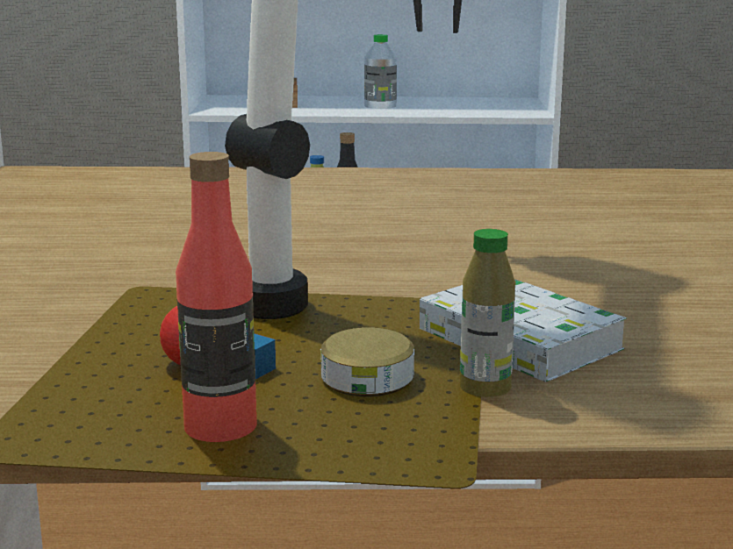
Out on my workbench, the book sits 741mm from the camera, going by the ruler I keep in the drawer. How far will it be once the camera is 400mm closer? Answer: 341mm.
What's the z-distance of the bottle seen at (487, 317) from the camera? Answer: 677mm.
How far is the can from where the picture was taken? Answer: 683mm.
